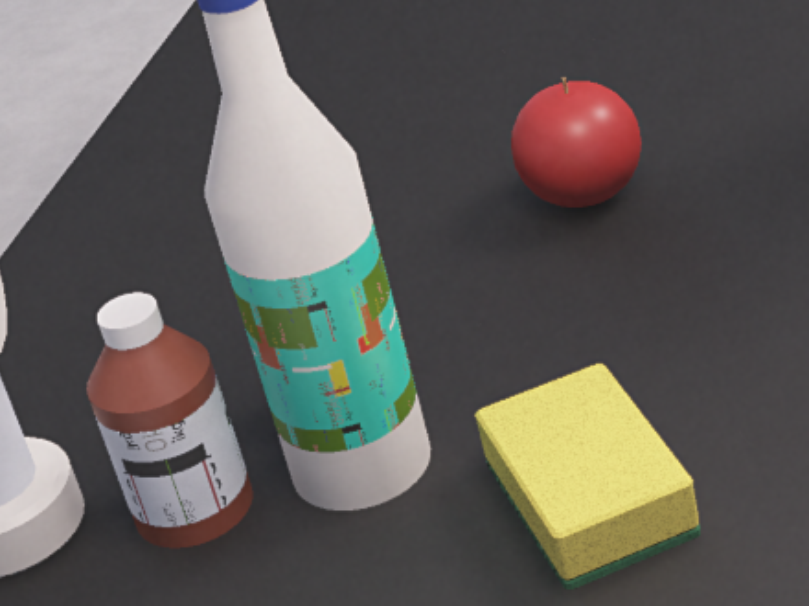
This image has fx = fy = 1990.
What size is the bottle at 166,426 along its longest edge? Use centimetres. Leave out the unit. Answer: 13.9
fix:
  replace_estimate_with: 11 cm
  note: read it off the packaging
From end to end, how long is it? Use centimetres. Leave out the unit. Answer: 11
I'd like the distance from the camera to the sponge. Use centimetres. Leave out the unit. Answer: 77.9
